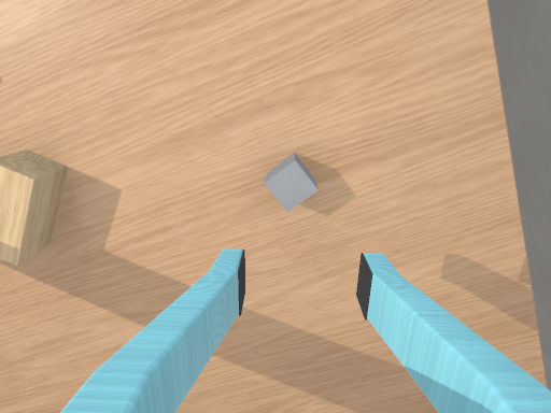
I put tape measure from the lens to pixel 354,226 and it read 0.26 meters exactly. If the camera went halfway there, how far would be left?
0.13 meters
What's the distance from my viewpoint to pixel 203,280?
0.114 meters
